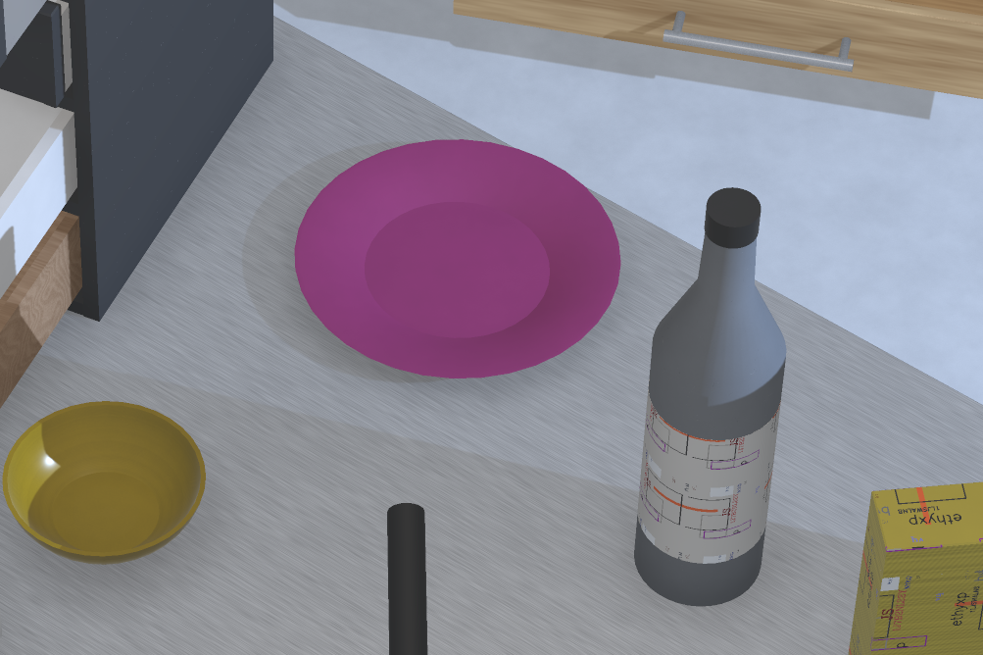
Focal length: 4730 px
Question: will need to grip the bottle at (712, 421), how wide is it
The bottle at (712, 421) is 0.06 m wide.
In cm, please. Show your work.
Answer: True size ≈ 6.0 cm (given)
Answer: 6.0 cm
